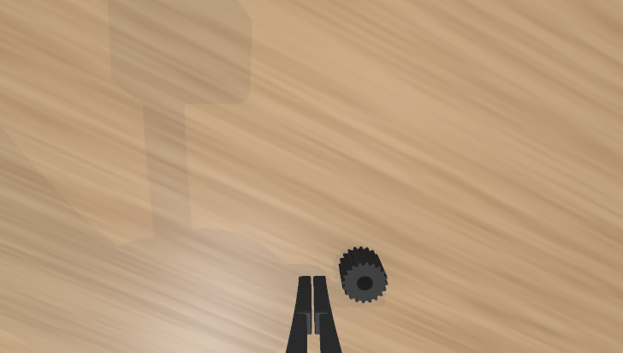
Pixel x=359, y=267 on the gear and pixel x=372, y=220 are 2.5 centimetres apart.
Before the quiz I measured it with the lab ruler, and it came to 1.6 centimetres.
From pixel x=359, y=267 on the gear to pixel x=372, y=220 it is 1.6 centimetres.
